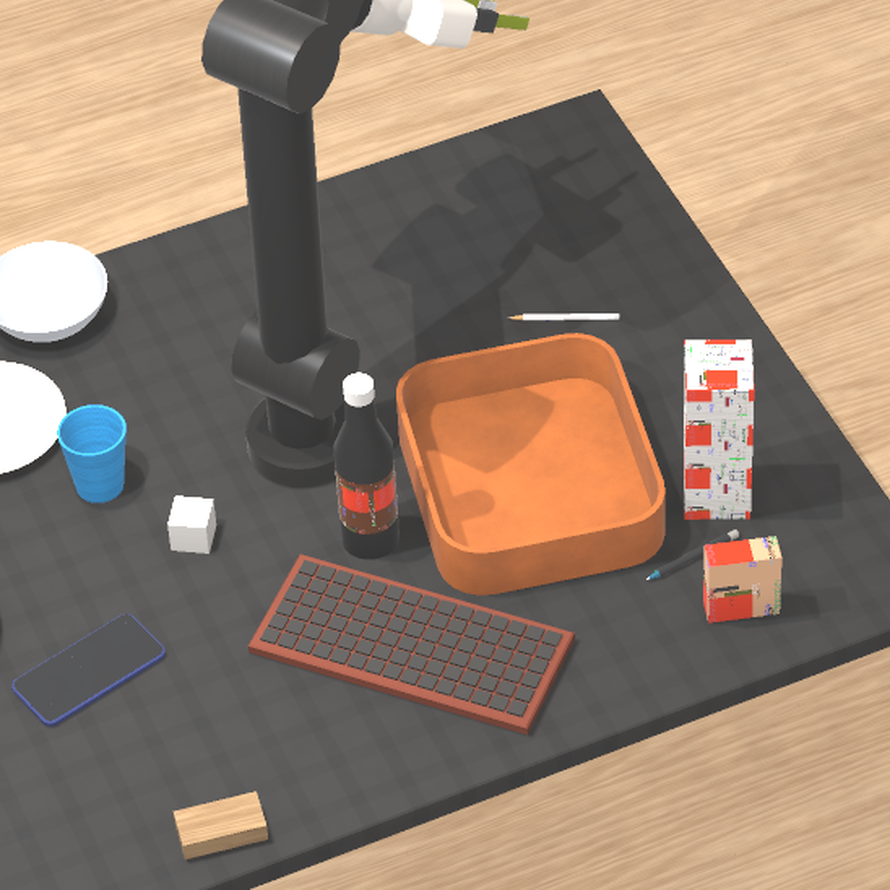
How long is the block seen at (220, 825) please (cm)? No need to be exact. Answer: Roughly 8cm
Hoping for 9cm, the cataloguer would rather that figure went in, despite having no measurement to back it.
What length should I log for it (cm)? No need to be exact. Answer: Roughly 8cm
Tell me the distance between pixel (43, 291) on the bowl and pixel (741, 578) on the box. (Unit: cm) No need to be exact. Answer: Roughly 89cm
